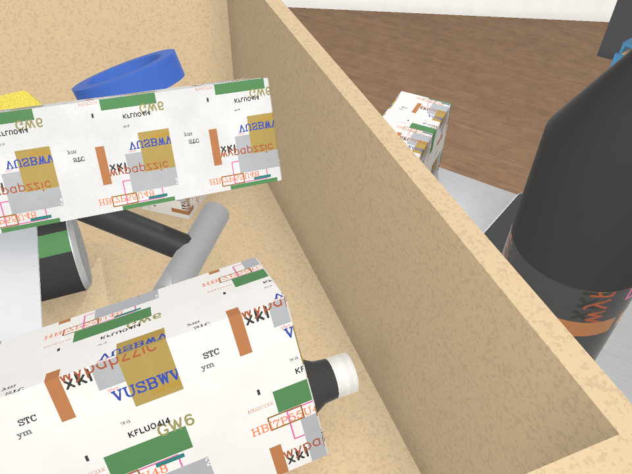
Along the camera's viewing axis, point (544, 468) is 207 mm out.
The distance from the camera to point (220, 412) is 283 mm.
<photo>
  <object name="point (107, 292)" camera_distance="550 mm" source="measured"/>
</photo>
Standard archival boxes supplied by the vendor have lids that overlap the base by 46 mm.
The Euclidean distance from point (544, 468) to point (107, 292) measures 441 mm.
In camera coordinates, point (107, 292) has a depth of 550 mm.
